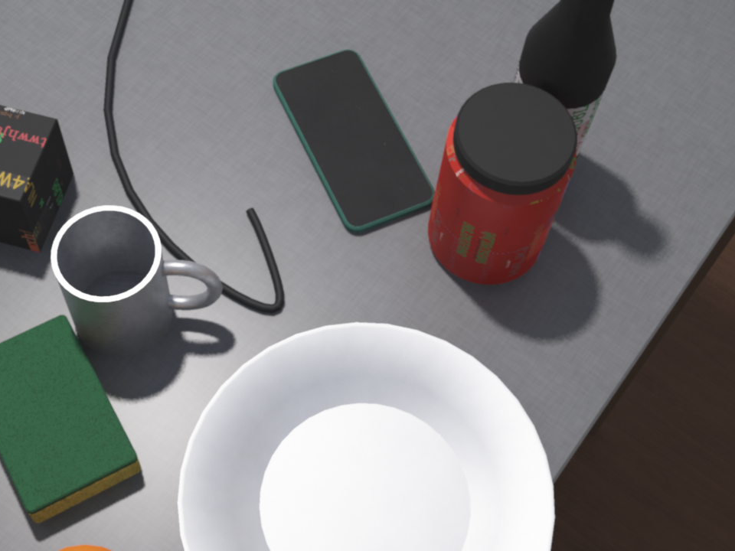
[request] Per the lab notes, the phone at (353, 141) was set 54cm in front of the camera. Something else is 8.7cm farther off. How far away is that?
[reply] 62.7cm.
